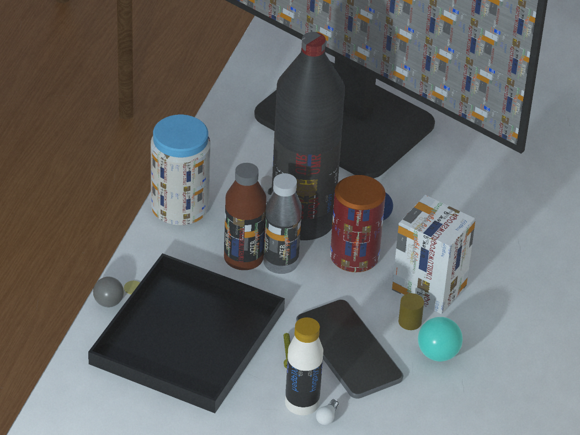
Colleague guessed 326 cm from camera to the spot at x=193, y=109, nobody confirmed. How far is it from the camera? 421 cm.
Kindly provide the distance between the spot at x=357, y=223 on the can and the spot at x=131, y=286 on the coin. 31 cm.
